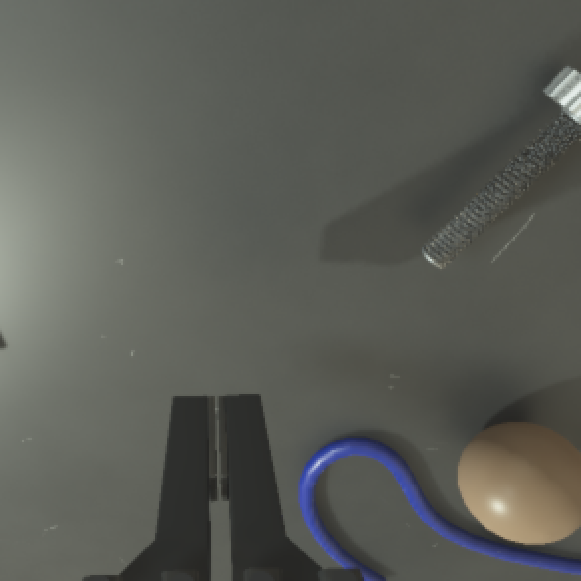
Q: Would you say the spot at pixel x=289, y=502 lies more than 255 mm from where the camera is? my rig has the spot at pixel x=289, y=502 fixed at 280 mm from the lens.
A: Yes.
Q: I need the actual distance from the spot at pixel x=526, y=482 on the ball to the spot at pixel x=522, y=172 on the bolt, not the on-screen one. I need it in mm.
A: 119
